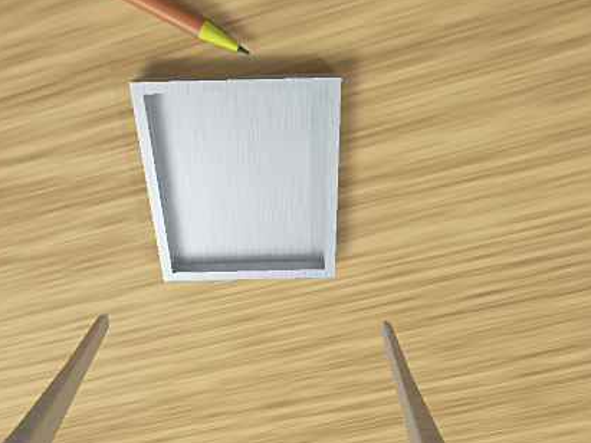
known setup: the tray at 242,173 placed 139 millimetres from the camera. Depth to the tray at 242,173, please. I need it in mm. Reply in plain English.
Based on your figure, 139 millimetres.

